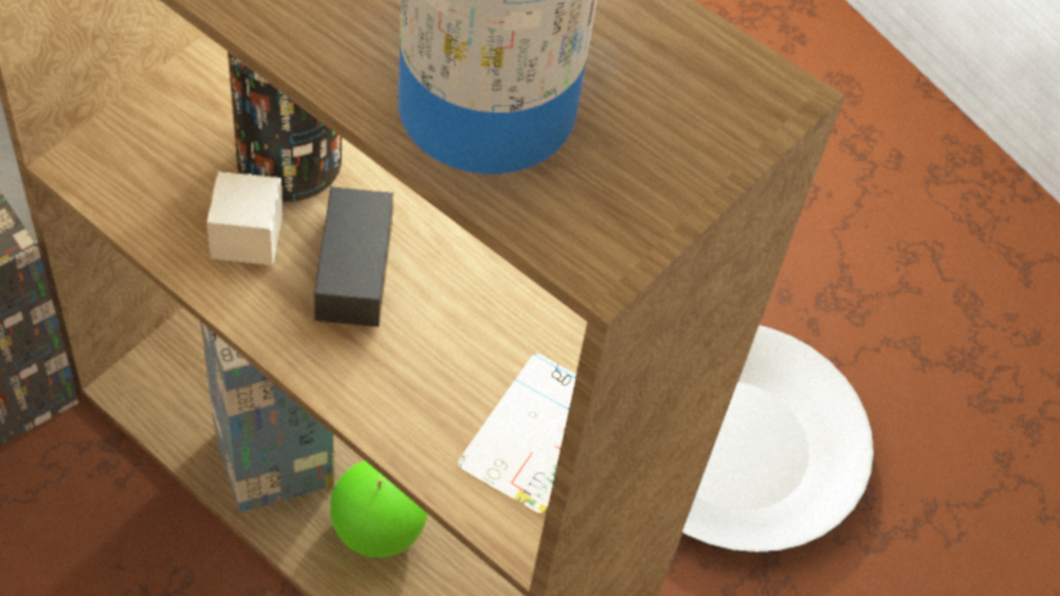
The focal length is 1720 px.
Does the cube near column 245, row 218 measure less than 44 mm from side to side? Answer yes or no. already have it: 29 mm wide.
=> yes
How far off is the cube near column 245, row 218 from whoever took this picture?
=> 704 mm
